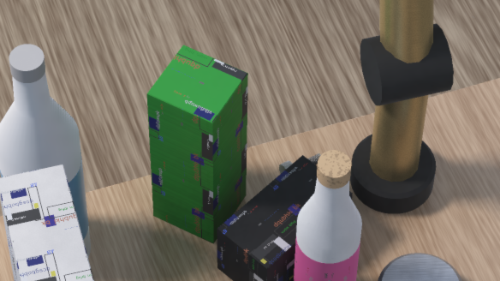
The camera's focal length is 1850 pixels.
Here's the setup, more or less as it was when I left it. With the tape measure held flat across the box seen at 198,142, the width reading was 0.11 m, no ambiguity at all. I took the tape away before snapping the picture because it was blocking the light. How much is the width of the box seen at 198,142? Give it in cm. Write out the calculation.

Physical size ≈ 11.0 cm (your figure)
So the width is 11.0 cm.
